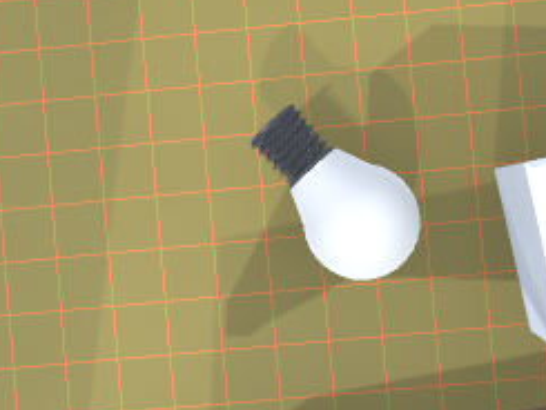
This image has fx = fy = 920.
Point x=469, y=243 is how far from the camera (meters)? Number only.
0.217
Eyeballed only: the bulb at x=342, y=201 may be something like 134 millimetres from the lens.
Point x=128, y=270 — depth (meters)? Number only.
0.224
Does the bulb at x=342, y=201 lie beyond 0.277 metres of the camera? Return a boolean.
false
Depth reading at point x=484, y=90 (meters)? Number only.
0.217
